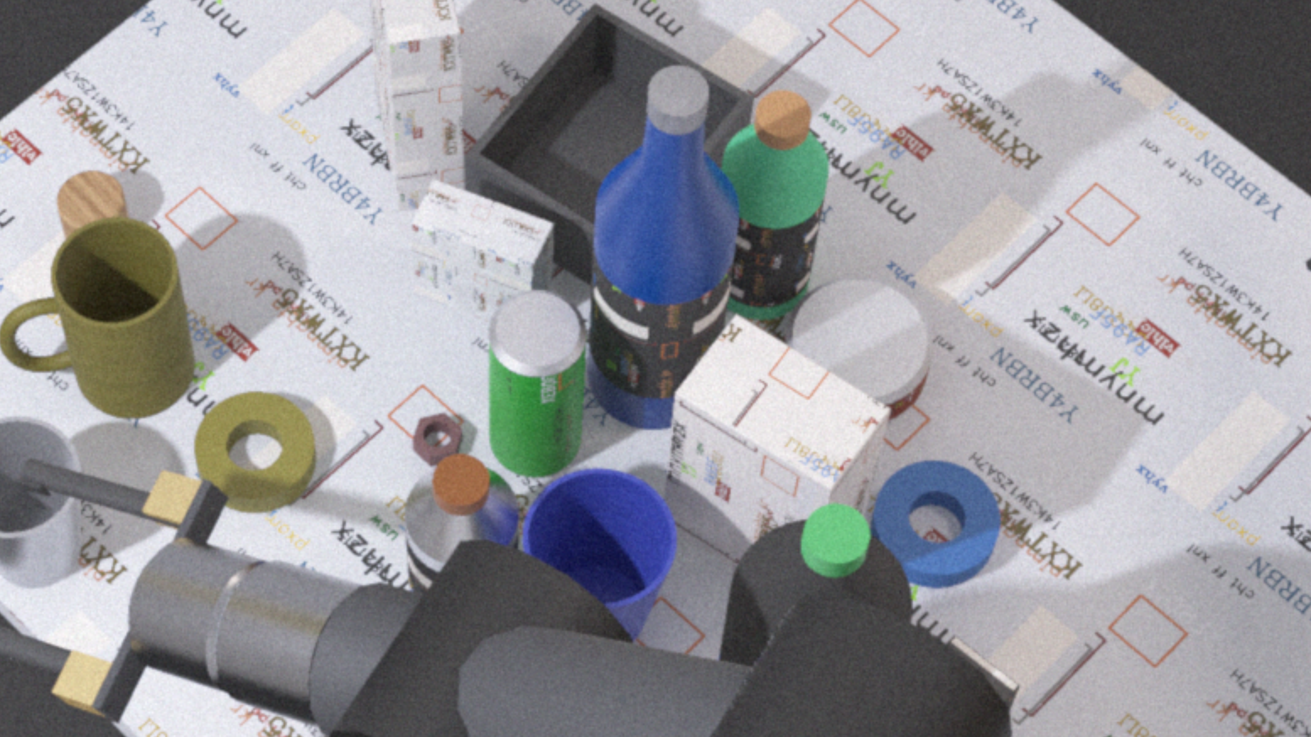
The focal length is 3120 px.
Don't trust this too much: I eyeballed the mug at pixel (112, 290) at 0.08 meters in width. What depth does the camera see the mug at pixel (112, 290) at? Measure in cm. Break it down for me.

True span: about 9.4 cm
Edges: (51, 279), (193, 353)
Apparent span = sqrt((193 - 51)^2 + (353 - 279)^2) = 160 px
Distance = focal length * true span / apparent span = 3120 * 9.4 / 160 = 183.3 cm
